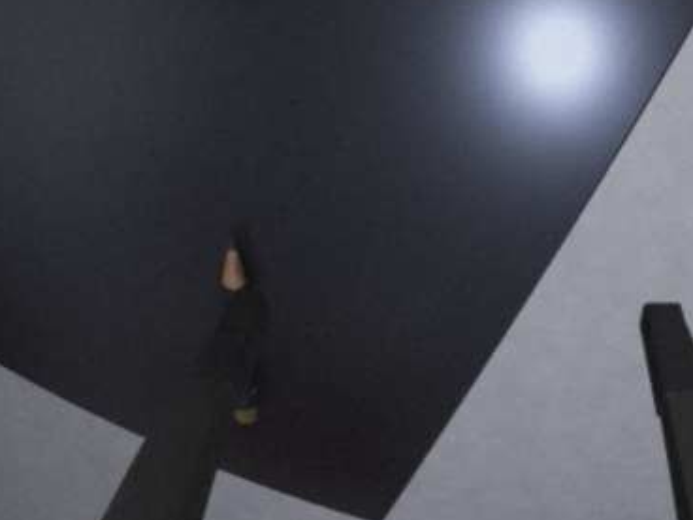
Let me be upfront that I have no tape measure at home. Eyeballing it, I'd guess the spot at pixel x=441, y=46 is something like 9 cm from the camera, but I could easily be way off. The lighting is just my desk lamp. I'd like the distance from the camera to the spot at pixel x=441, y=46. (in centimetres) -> 22 cm
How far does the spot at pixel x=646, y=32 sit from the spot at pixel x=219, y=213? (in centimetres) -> 20 cm
